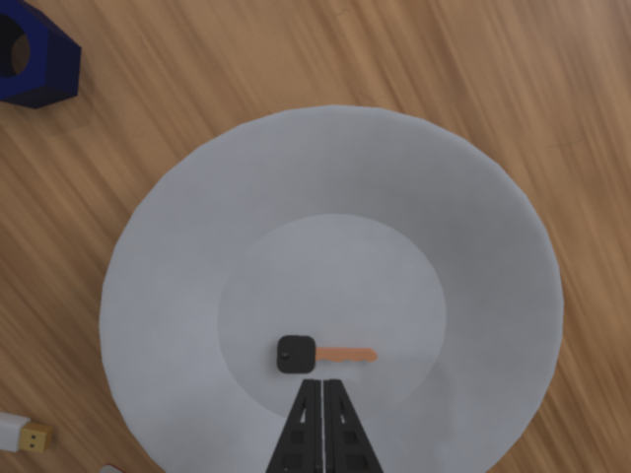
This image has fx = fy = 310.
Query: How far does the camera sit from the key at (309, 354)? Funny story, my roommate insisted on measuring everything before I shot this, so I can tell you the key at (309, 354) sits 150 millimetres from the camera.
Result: The depth of the key at (309, 354) is 150 millimetres.
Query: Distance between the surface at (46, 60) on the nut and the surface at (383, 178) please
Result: Between the surface at (46, 60) on the nut and the surface at (383, 178), the distance is 131 millimetres.
